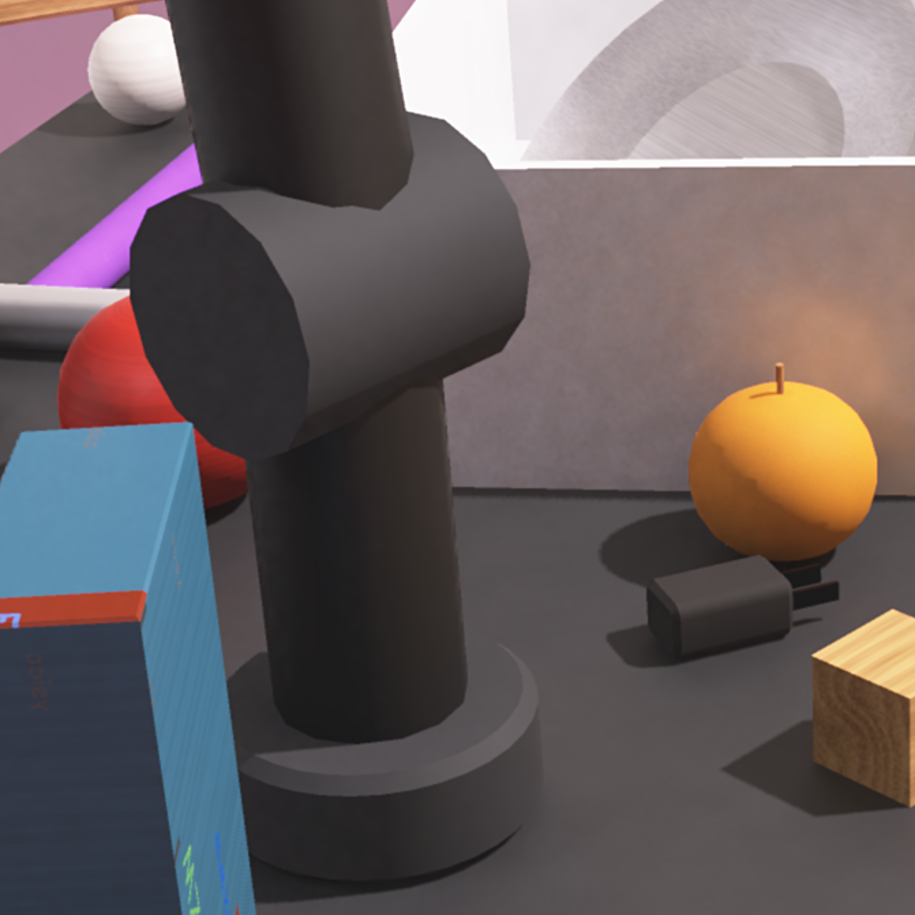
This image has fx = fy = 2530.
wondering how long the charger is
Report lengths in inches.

Around 2.4 inches, longest side.

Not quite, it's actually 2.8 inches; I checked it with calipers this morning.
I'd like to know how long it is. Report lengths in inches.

2.8 inches end to end.

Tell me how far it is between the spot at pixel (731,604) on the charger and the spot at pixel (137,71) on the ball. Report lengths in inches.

Straight line: 28.5 inches.

